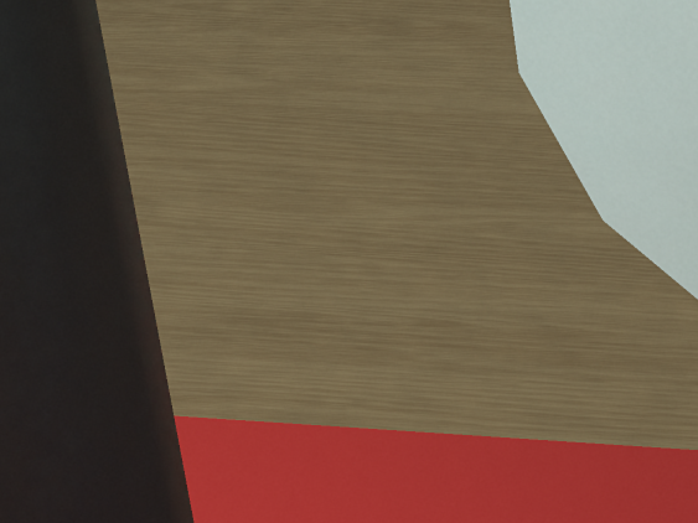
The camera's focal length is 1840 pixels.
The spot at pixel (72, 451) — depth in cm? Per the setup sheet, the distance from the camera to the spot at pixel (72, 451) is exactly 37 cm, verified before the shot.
Using the given value, 37 cm.
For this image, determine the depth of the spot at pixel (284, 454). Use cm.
Depth: 95.8 cm.
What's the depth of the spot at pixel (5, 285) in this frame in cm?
It's 34.8 cm away.
